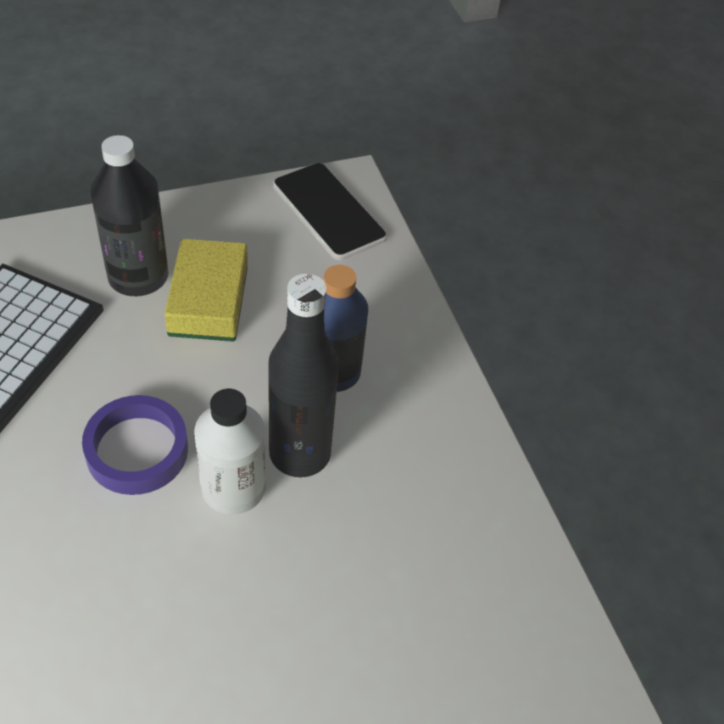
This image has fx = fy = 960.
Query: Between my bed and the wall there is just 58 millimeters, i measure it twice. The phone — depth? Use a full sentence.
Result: The phone has a depth from the camera of 1119 millimeters.
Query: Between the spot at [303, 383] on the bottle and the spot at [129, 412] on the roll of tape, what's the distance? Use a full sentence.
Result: The Euclidean distance from the spot at [303, 383] on the bottle to the spot at [129, 412] on the roll of tape measures 221 millimeters.
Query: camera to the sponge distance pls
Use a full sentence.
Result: Measured from the camera, the sponge is 1000 millimeters away.
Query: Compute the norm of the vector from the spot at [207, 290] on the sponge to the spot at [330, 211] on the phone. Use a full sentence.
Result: From the spot at [207, 290] on the sponge to the spot at [330, 211] on the phone it is 204 millimeters.
